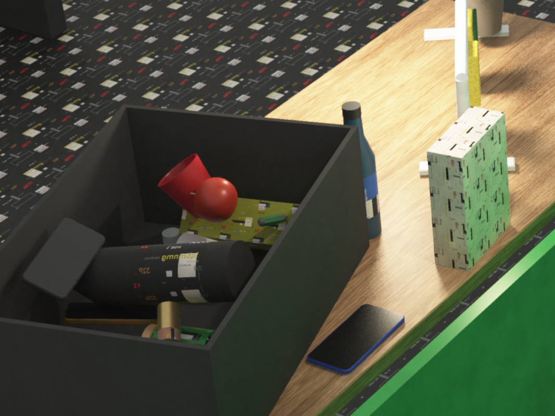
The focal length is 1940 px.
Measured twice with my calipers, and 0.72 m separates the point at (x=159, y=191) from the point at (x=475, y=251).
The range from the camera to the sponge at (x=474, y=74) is 4.41 m.
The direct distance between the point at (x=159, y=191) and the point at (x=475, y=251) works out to 0.72 m.
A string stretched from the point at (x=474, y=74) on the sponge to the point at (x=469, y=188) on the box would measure 0.53 m.
